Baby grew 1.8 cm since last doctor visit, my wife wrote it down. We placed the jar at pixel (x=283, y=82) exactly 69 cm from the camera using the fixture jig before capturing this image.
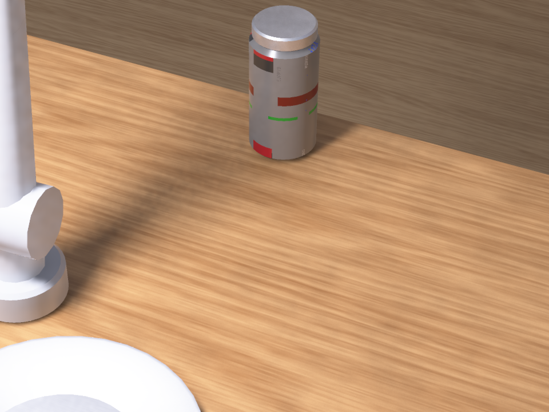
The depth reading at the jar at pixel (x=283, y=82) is 69 cm.
